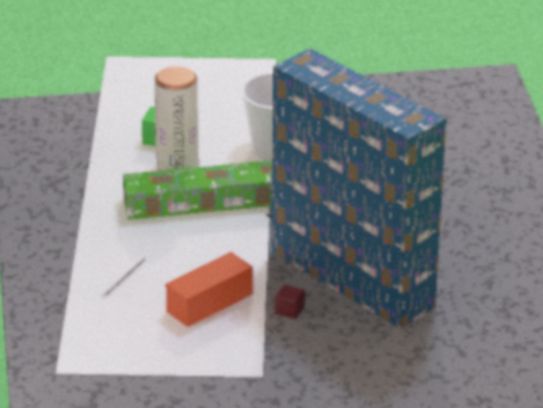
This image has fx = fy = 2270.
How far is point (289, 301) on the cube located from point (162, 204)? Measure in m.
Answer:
Straight line: 0.25m.
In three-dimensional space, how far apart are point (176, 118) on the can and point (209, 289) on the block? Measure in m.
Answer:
~0.29m
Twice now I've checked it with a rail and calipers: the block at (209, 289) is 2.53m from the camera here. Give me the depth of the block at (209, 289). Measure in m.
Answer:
Depth: 2.53m.
